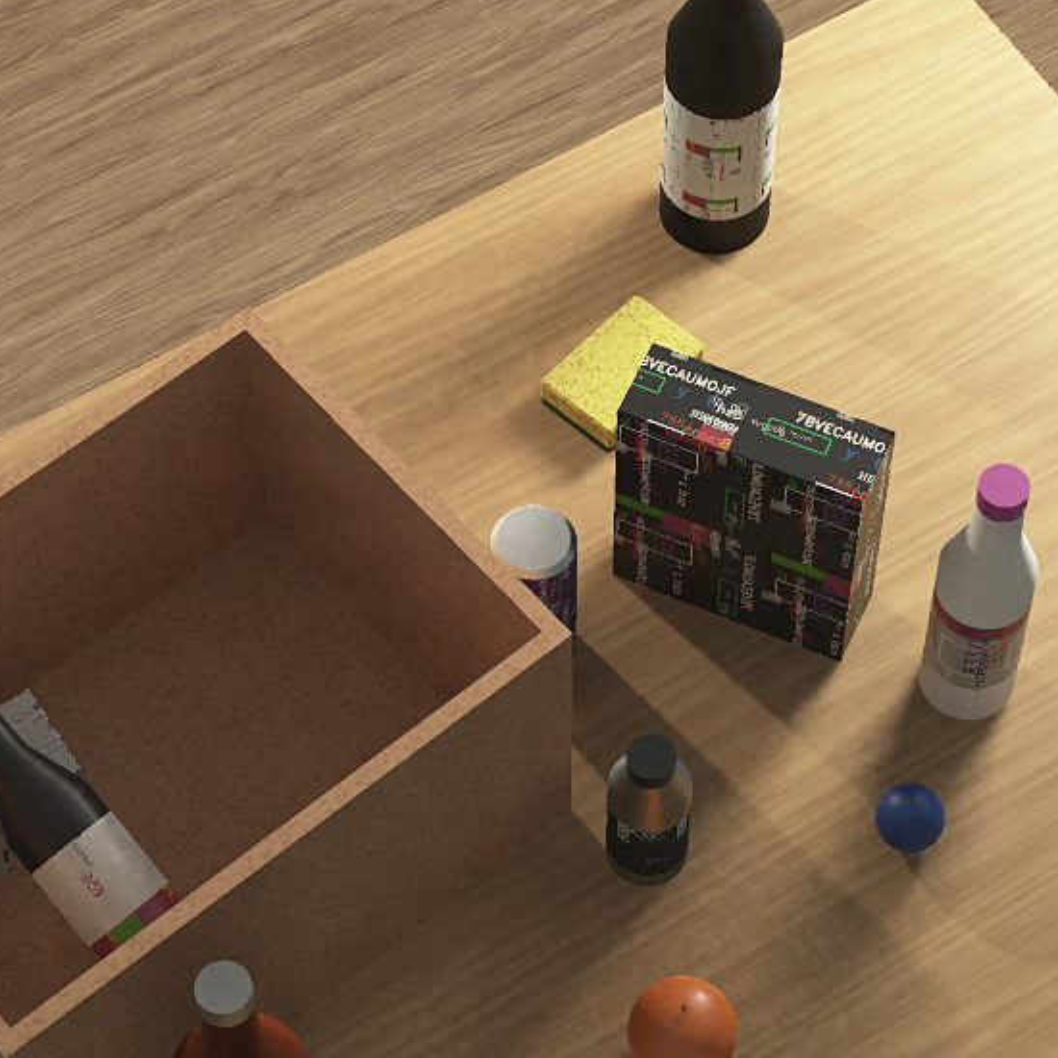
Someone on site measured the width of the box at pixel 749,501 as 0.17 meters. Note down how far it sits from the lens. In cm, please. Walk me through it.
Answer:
Physical size = 17.0 cm (from the question)
Endpoints: (616, 454), (877, 550)
Apparent size = √((877 - 616)² + (550 - 454)²) = 278 px
Focal length ≈ 3660 px
Depth = focal length · physical size / apparent size = 3660 · 17.0 / 278 = 223.8 cm
